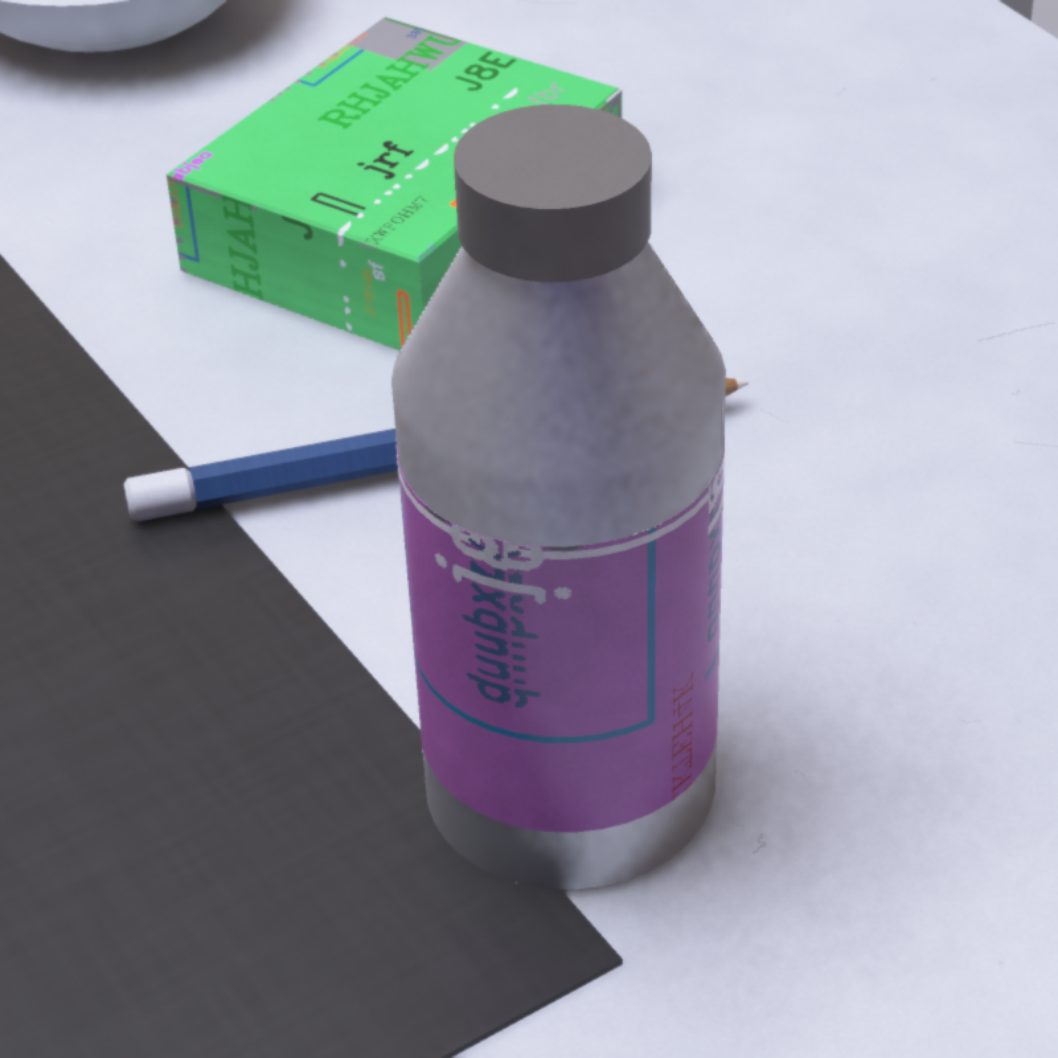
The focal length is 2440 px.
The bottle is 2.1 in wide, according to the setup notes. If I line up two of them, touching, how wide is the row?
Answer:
That comes to 4.2 in.
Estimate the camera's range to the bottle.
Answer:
Relative to the camera, the bottle sits at a depth of 15.3 in.
